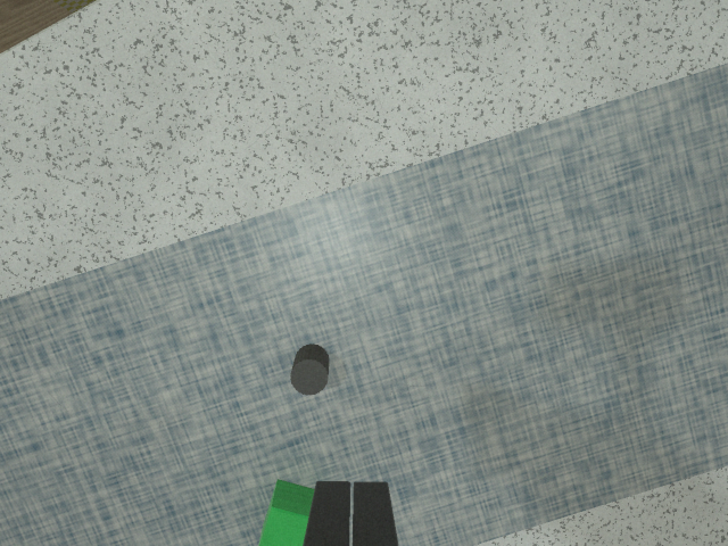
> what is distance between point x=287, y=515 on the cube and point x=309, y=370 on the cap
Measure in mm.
88
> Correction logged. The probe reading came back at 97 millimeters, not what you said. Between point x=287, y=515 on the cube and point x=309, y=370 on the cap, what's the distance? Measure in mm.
97
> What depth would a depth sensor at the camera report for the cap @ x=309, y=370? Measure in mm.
354
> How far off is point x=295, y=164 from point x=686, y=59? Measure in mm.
258
